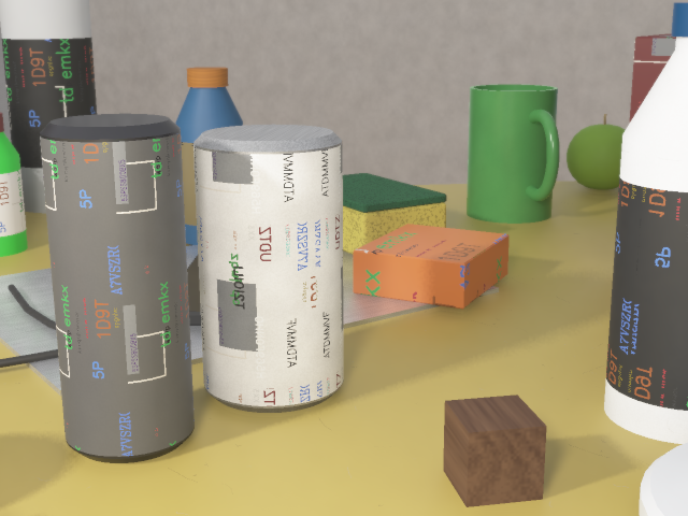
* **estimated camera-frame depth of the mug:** 0.789 meters.
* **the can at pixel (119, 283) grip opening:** 0.052 meters.
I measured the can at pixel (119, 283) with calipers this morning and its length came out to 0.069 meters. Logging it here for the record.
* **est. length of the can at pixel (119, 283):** 0.069 meters.
